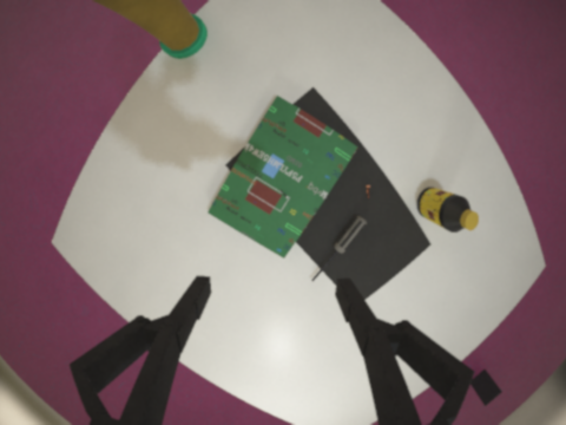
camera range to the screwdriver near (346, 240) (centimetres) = 44.7
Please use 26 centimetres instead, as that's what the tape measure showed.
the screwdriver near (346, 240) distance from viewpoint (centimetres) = 26
